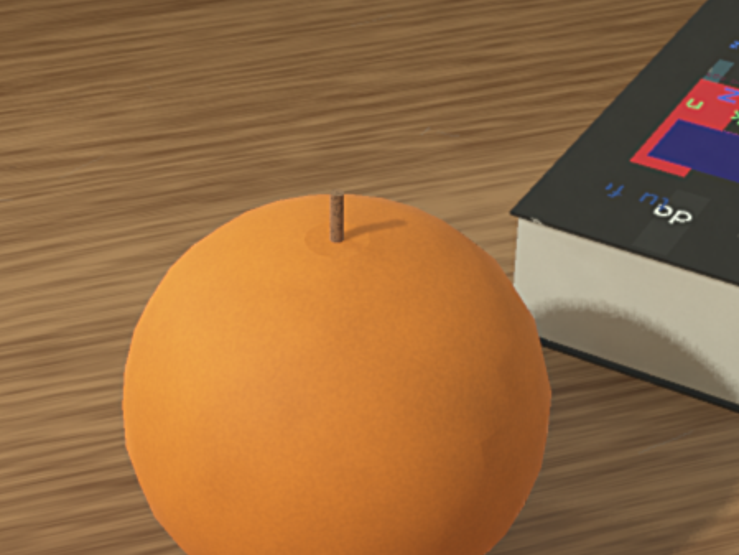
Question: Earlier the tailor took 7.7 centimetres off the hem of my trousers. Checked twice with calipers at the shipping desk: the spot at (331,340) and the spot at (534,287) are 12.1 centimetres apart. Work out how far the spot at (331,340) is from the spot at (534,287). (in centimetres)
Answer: 12.1 cm

